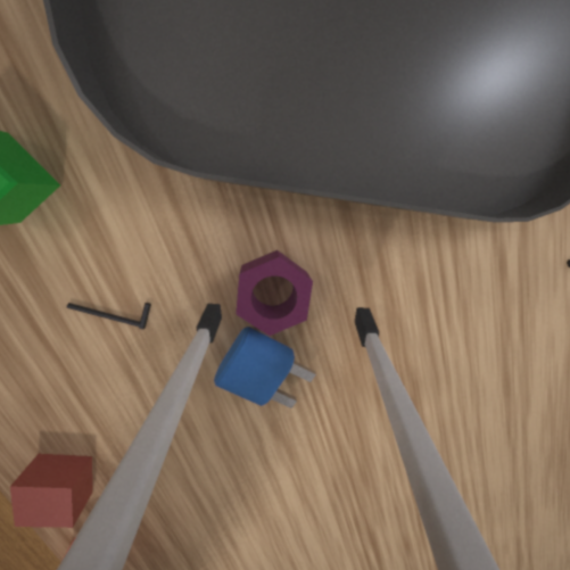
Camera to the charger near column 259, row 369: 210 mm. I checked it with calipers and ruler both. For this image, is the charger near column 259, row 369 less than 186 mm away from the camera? Nope.
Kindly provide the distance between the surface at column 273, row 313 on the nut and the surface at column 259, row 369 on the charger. 42 mm
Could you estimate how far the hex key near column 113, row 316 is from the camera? The camera is 213 mm from the hex key near column 113, row 316.
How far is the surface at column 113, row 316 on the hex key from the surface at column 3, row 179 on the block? 103 mm
